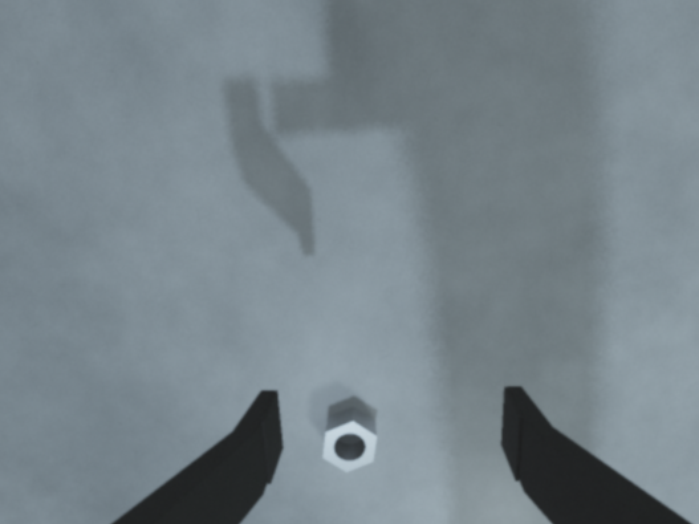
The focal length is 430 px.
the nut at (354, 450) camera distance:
22.5 centimeters.
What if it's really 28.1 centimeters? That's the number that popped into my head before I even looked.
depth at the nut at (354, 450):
22.5 centimeters.
